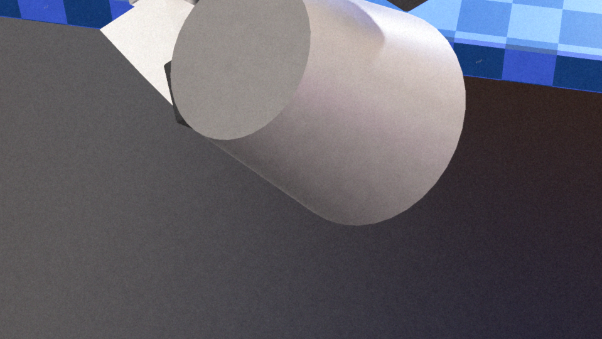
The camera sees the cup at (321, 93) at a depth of 0.445 m.
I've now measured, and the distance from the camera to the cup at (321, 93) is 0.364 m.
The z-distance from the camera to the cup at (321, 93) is 0.364 m.
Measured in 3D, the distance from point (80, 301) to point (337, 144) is 1.137 m.
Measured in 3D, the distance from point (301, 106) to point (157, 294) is 1.139 m.
